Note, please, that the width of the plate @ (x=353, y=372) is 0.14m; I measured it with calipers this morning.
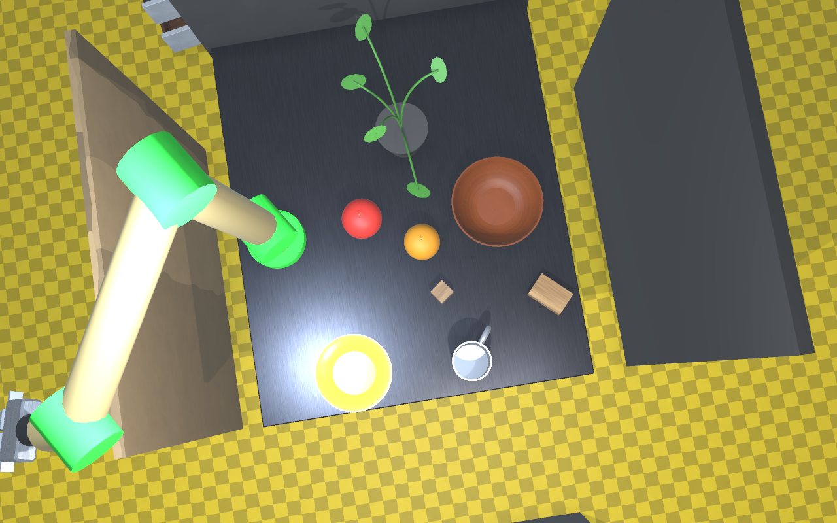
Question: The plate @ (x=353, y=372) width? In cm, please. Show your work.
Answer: Actual size ~ 14.0 cm (given)
So the width is 14.0 cm.
